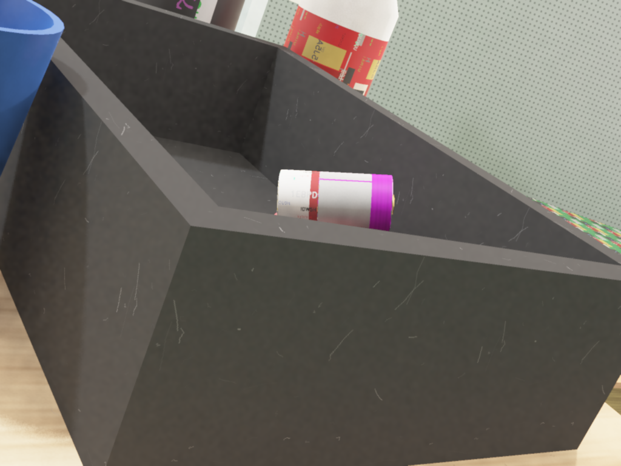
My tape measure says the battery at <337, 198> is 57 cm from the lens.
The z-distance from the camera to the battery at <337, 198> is 57 cm.
